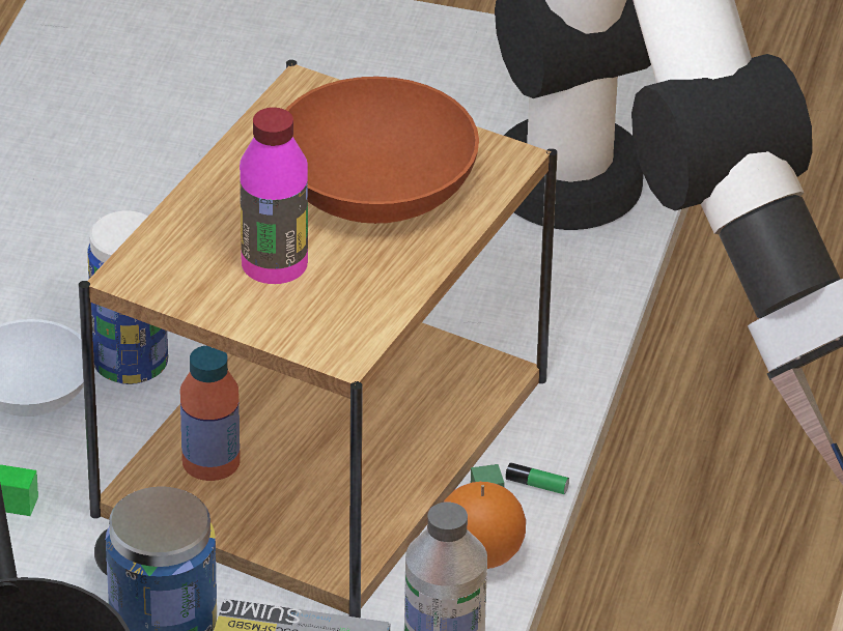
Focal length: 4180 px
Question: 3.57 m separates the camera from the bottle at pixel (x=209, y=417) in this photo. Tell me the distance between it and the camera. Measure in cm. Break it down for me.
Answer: Distance = 357.0 cm, as given
There's nothing to calculate: the depth is 357.0 cm.
